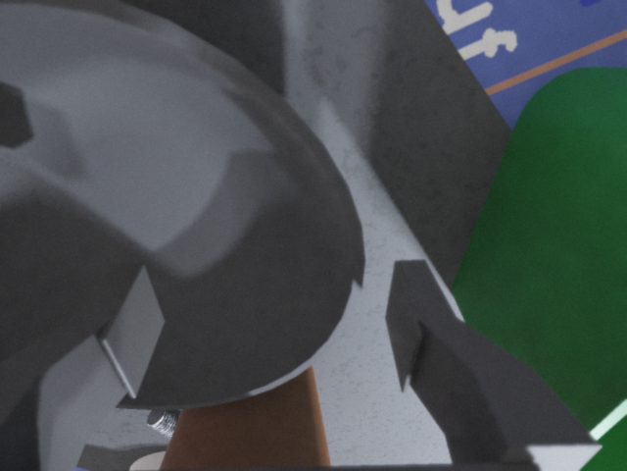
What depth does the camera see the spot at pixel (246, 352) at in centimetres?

14.5 cm.

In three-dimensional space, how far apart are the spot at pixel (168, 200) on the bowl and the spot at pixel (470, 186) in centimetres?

10.7 cm.

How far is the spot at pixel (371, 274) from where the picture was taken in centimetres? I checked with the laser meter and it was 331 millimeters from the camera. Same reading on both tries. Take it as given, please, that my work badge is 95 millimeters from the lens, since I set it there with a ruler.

33.1 cm.

